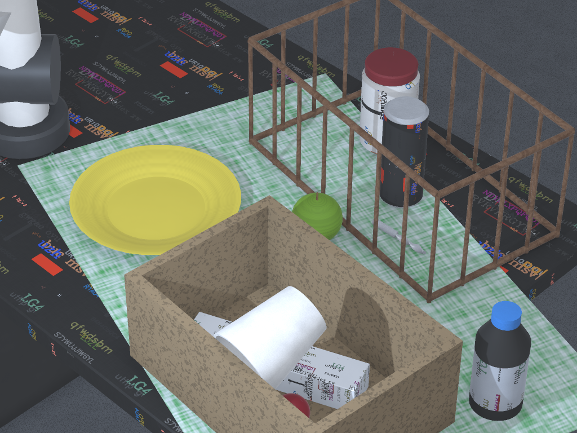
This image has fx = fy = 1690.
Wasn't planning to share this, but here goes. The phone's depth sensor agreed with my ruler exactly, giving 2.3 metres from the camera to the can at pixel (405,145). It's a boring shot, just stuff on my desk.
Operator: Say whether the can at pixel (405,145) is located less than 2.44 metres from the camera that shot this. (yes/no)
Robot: Yes
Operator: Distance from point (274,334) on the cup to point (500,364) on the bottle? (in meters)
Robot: I get 0.28 metres.
